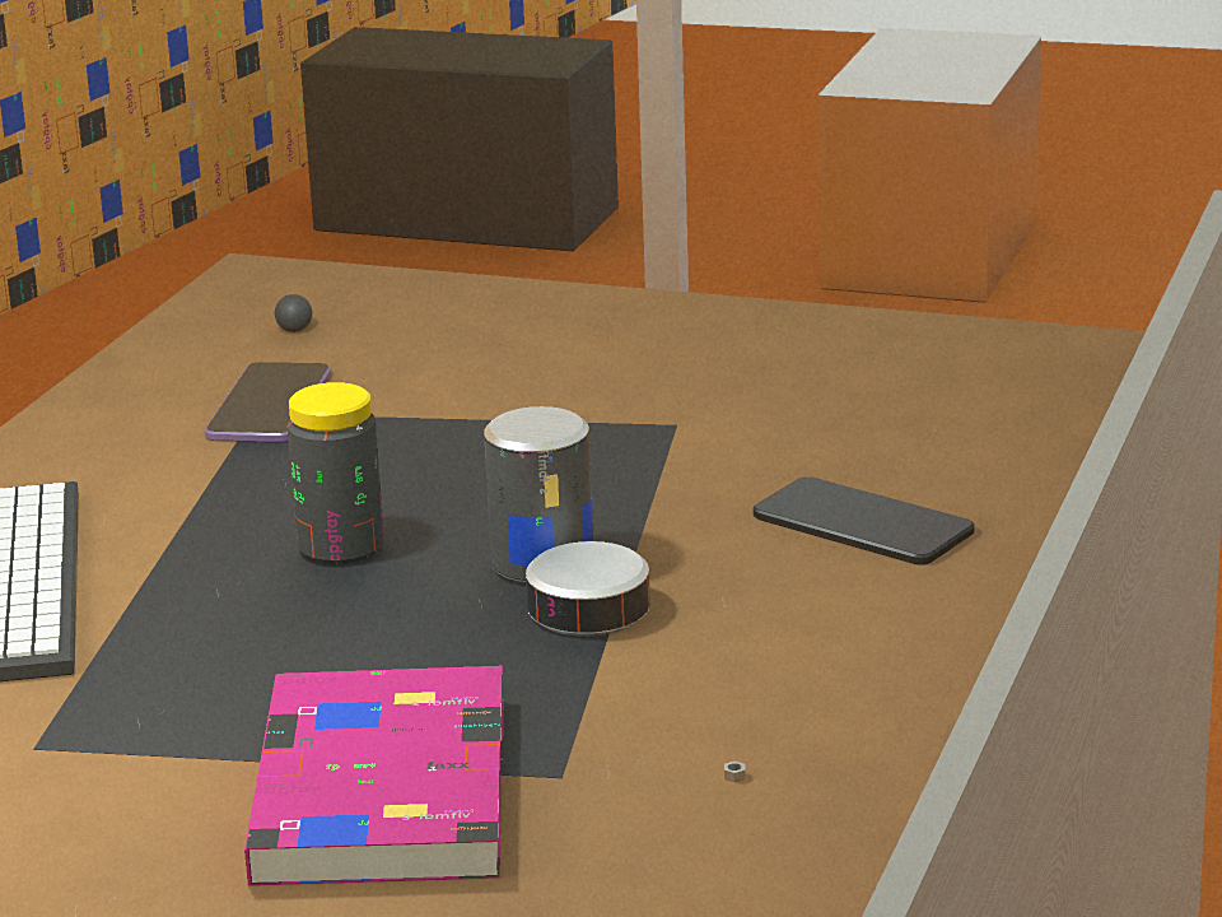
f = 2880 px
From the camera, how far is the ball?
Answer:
Approx. 2.51 m
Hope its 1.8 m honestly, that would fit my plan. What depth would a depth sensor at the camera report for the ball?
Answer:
Approx. 2.51 m
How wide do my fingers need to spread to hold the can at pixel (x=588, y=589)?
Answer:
Approx. 0.08 m
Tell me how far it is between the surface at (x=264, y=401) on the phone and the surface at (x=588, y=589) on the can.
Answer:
Approx. 0.5 m
